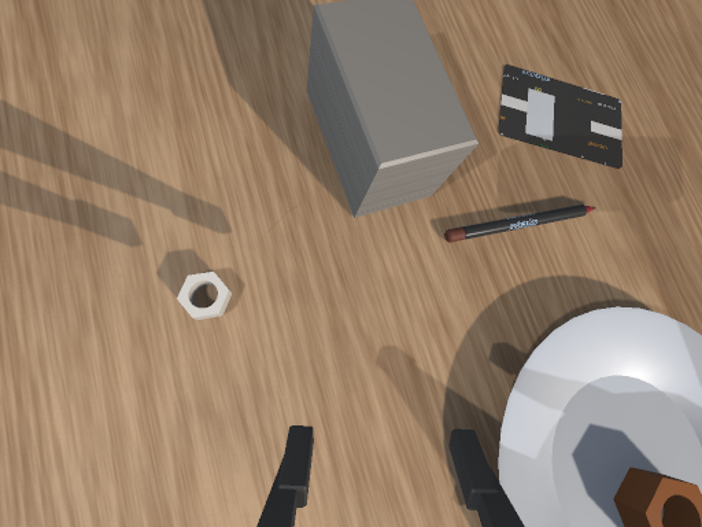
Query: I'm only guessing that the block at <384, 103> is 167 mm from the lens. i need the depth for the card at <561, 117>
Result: The distance between the lens and the card at <561, 117> is 235 mm.
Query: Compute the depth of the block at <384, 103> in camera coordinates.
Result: The camera sees the block at <384, 103> at a depth of 148 mm.
